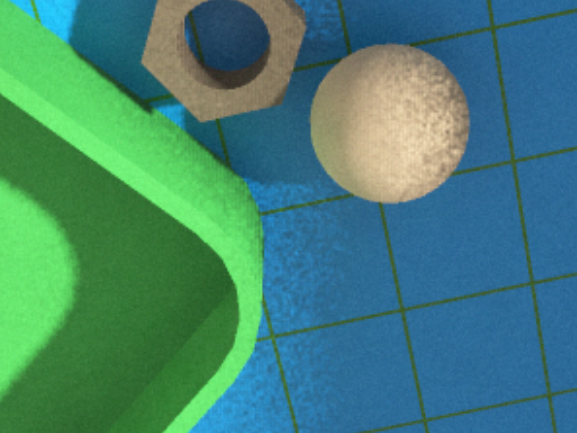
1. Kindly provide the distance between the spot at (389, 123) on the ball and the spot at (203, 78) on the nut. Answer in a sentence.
A straight line from the spot at (389, 123) on the ball to the spot at (203, 78) on the nut would be 5.5 cm long.
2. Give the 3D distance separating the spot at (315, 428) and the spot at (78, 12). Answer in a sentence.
The distance from the spot at (315, 428) to the spot at (78, 12) is 15.2 cm.
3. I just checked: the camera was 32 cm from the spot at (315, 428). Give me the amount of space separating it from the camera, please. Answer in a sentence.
The camera depth at the spot at (315, 428) is 32 cm.
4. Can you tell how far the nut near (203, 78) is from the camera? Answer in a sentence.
The camera is separated from the nut near (203, 78) by 25.8 cm.
